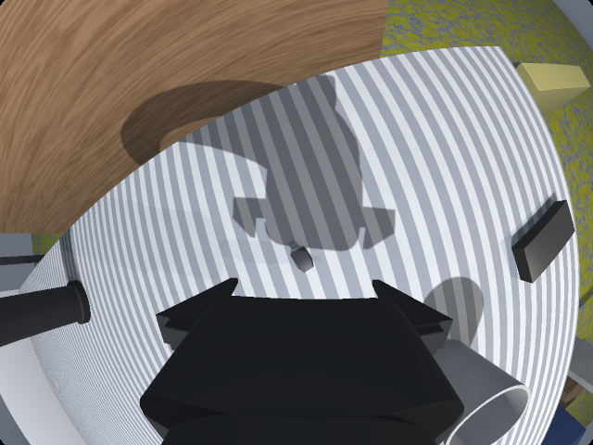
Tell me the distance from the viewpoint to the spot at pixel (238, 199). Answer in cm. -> 22.9
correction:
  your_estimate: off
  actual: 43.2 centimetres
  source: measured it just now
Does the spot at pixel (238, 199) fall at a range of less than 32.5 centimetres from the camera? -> No
